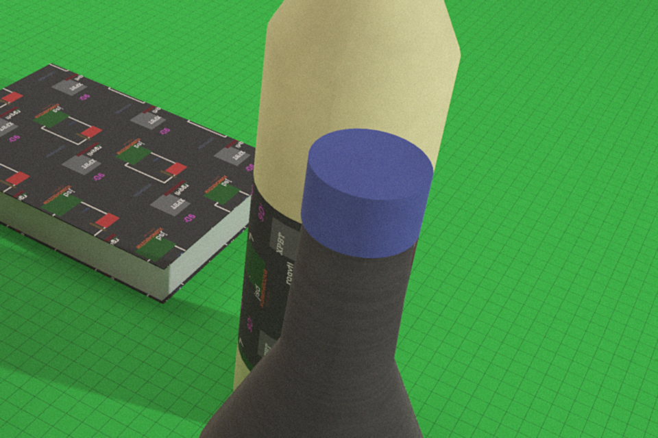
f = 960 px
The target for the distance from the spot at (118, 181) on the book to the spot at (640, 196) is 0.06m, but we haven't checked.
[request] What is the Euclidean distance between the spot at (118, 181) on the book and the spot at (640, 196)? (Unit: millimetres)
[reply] It's about 420 mm.
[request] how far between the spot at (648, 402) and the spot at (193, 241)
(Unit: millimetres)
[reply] I'd say 305 mm.
